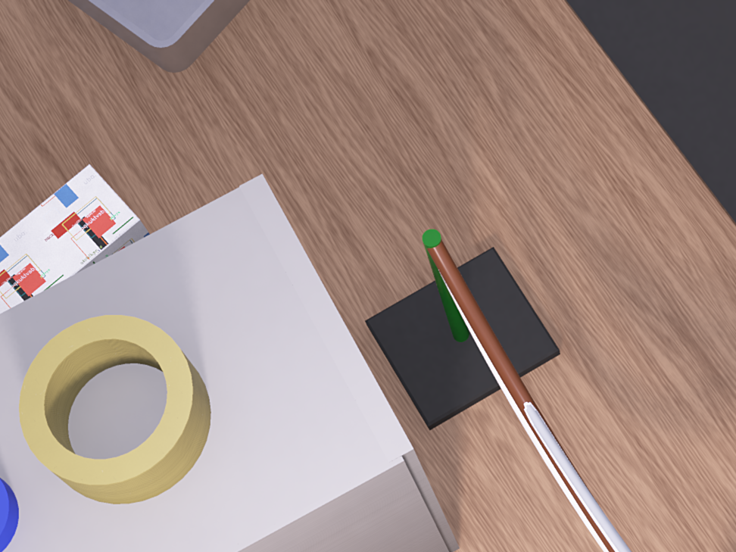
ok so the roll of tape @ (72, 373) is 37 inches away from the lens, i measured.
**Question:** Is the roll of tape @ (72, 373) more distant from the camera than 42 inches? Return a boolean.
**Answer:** False

